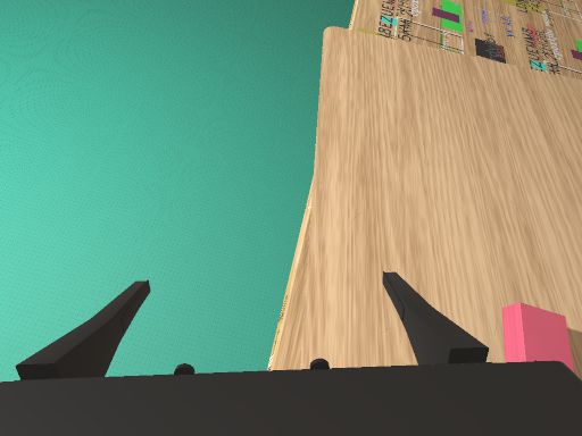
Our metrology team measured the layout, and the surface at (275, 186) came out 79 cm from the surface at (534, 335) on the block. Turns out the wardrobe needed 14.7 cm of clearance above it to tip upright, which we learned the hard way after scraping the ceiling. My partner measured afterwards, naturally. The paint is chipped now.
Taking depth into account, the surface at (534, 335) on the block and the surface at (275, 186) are 79 cm apart.
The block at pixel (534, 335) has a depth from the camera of 16.9 cm.
